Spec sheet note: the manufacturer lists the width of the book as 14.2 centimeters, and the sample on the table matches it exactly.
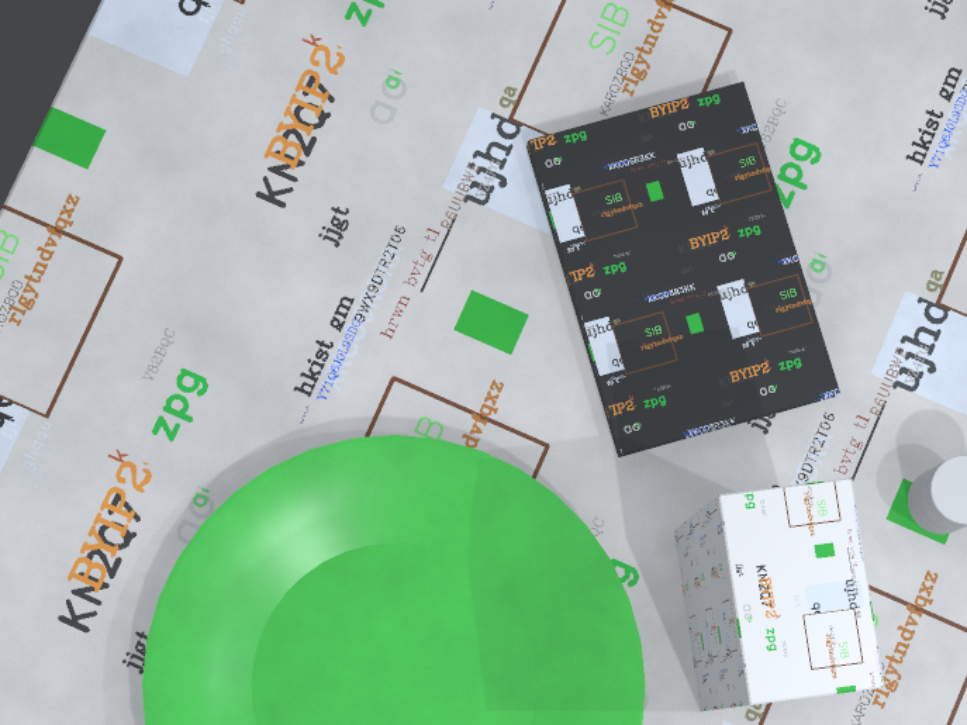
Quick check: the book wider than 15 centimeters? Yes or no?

No

